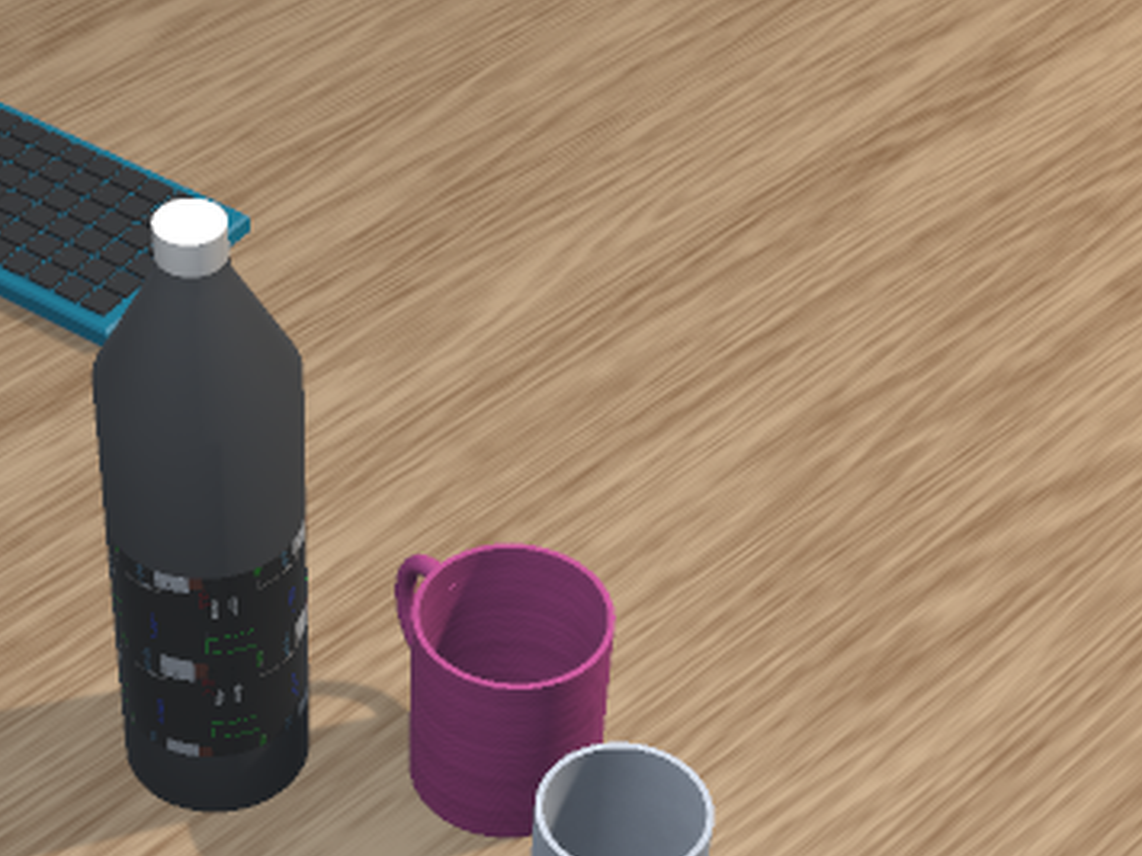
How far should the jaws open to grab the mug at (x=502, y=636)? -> Around 8.8 cm, I'd say.
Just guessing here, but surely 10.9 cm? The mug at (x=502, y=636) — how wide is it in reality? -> Just about 8.8 cm.
